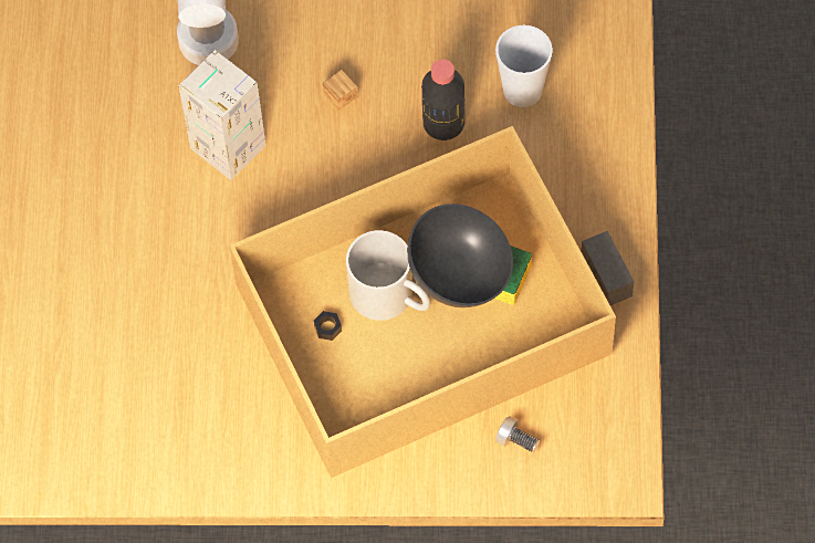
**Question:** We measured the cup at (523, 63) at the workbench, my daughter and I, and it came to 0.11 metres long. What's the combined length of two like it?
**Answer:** 0.22 metres.

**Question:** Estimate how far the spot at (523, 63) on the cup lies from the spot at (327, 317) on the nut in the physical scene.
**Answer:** 0.44 metres.

